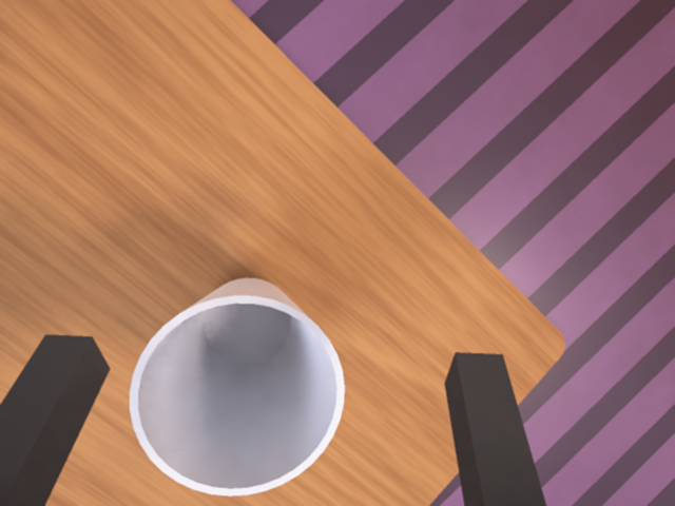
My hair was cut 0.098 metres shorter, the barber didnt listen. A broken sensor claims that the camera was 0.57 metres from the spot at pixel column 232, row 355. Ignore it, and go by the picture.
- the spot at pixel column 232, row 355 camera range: 0.28 metres
